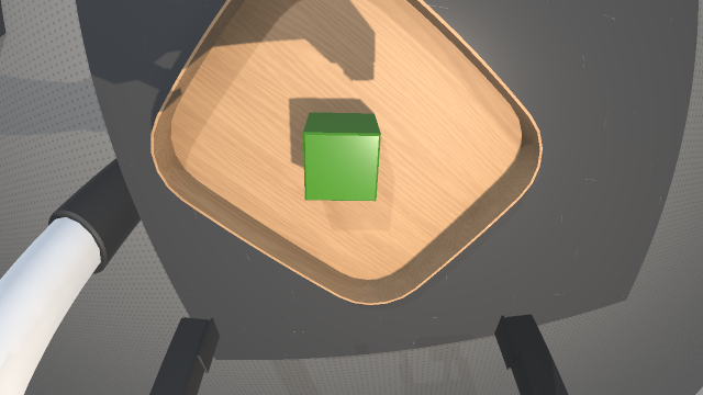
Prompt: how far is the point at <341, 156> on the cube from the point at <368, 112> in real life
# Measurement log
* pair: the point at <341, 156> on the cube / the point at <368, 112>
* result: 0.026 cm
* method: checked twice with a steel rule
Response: That 0.026 cm doesn't fit this picture. I'd estimate 5.9 cm.

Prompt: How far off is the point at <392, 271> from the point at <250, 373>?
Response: 143.5 cm

